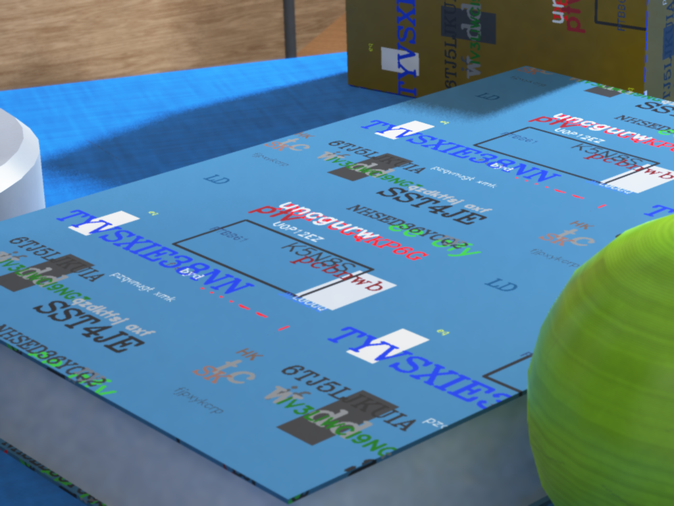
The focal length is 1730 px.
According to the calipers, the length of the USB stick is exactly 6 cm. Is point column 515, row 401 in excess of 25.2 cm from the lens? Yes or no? yes
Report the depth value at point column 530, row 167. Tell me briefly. Approximately 45.8 cm.
